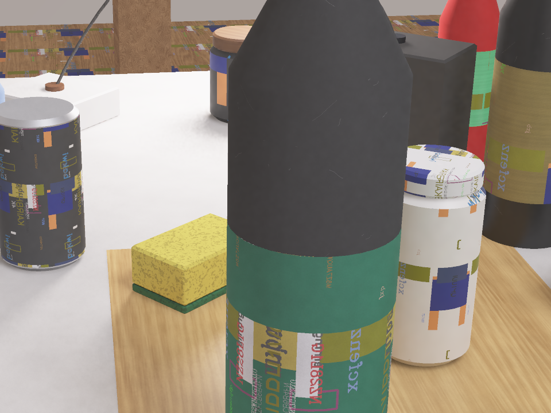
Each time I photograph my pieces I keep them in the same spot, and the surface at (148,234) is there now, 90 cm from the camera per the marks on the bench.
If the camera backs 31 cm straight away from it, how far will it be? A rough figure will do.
121 cm
